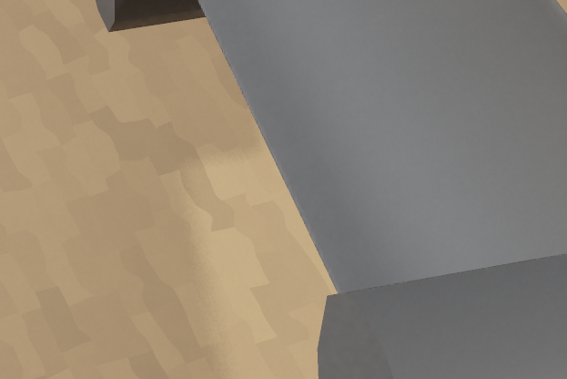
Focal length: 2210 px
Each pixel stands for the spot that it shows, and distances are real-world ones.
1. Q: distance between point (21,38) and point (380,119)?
48.9 cm.
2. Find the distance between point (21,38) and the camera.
92.4 cm.
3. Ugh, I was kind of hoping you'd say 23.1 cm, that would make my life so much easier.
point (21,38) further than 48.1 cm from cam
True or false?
True.
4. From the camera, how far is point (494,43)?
46.2 cm.
